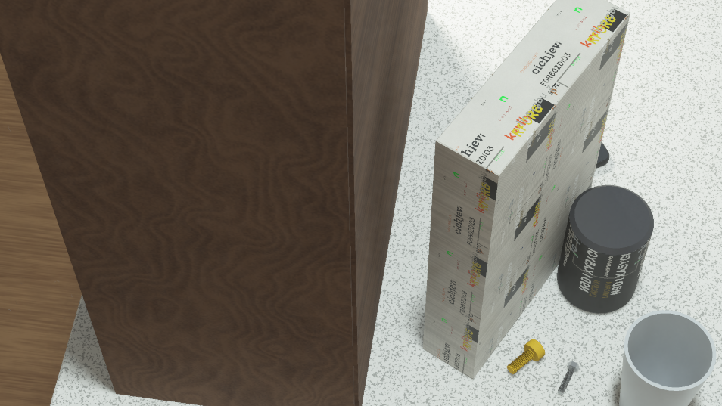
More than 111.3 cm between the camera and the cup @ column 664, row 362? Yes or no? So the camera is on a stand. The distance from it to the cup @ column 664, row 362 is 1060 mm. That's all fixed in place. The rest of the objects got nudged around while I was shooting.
No.
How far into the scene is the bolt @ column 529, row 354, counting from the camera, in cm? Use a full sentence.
The camera sees the bolt @ column 529, row 354 at a depth of 108.8 cm.
